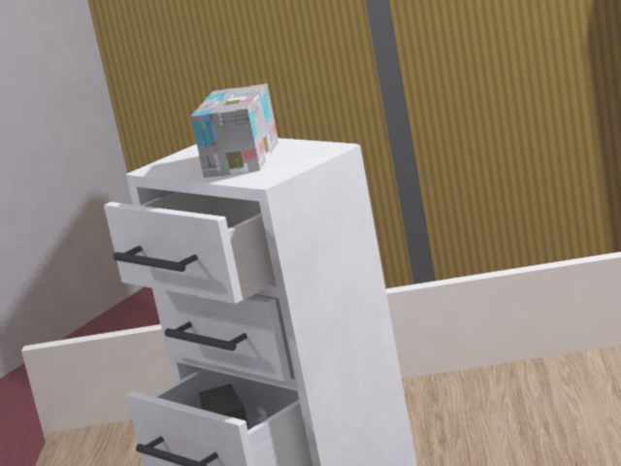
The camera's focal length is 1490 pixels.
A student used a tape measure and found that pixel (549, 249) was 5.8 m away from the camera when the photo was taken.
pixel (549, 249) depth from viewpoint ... 5.8 m
